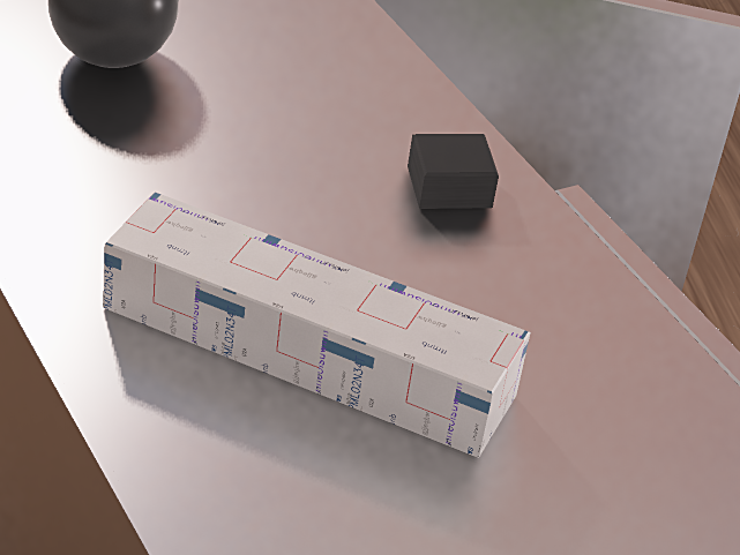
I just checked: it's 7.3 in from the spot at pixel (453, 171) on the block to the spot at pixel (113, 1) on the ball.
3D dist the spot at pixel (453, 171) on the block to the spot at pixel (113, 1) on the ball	7.3 in.
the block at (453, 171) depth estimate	34 in.
